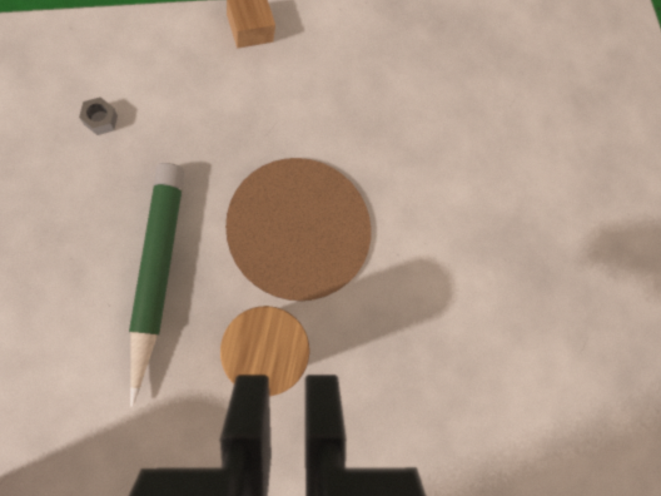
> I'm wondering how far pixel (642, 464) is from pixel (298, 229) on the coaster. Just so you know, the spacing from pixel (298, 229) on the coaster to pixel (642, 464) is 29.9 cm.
29.9 cm
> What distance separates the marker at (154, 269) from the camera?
27.6 cm
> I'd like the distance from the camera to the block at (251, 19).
32.7 cm
